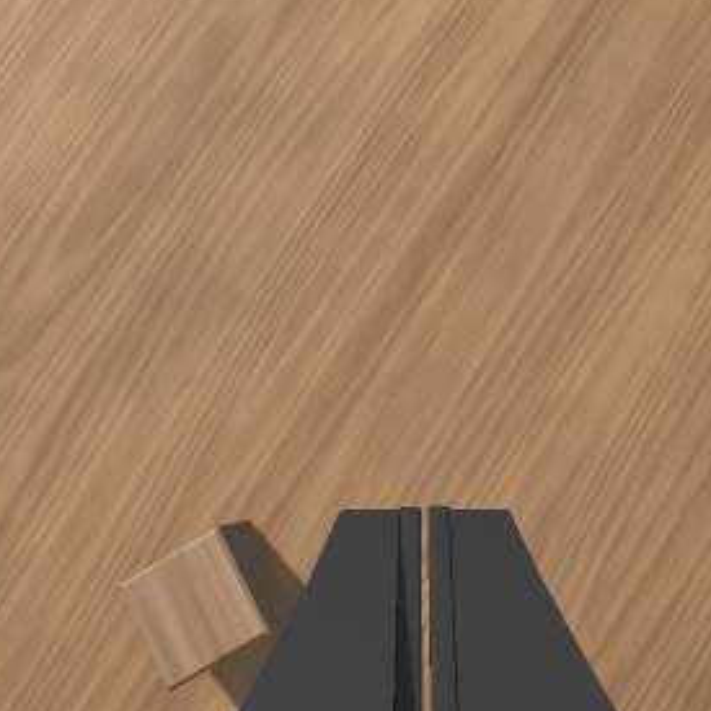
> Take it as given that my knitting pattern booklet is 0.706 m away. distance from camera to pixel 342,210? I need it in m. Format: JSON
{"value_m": 0.24}
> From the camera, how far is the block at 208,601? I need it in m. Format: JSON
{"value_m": 0.209}
